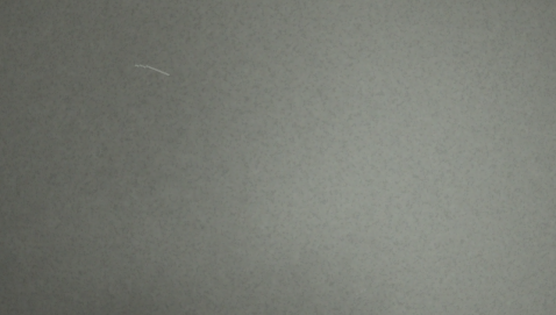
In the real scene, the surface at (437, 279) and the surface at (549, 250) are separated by 2.5 inches, point to point.
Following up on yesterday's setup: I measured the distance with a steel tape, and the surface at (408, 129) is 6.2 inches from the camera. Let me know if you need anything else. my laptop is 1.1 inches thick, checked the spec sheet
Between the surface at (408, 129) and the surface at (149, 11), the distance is 5 inches.
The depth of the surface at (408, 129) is 6.2 inches.
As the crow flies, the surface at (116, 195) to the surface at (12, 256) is 3.3 inches.
